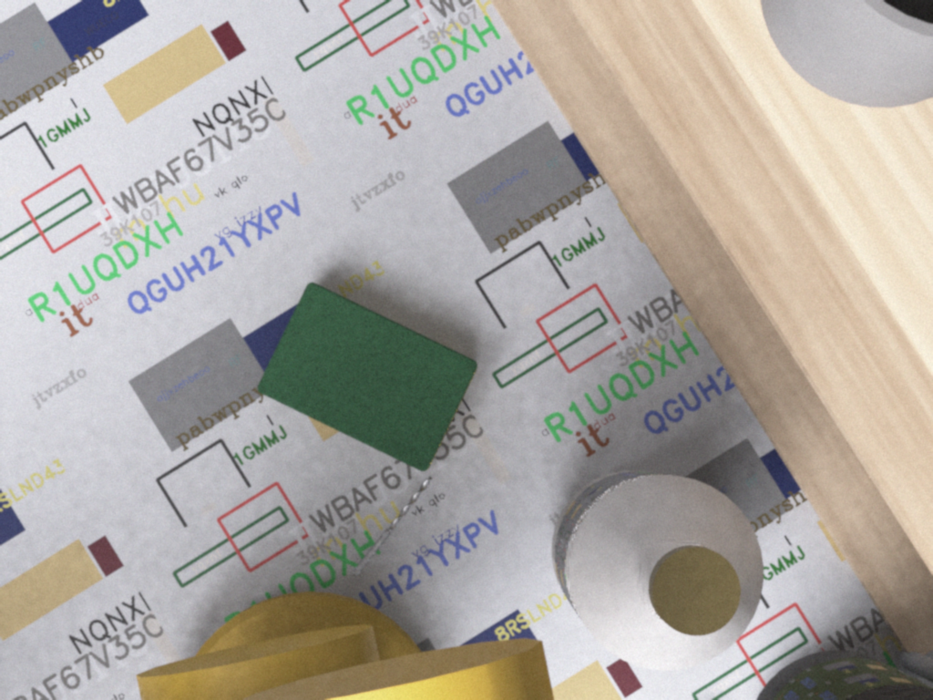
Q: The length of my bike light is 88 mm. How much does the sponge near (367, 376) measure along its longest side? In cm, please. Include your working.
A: Depth ≈ 103.7 cm
Edge pixels: (283, 335), (452, 418)
Apparent span = √((452 − 283)² + (418 − 335)²) = 188 px
Focal length ≈ 2250 px
Physical span = depth × apparent span / focal length = 103.7 × 188 / 2250 = 8.7 cm
